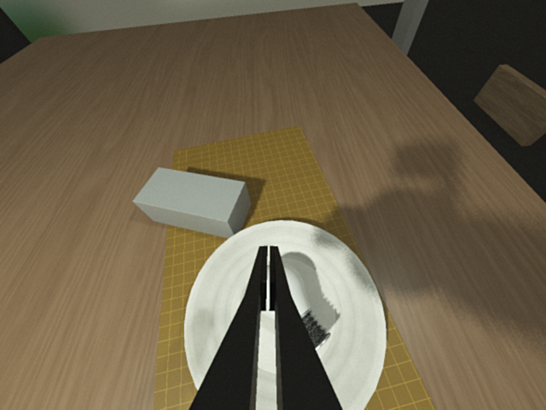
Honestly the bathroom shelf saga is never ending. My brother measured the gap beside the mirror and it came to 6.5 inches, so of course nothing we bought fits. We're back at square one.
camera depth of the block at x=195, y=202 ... 9.7 inches
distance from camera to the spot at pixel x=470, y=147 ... 12.9 inches
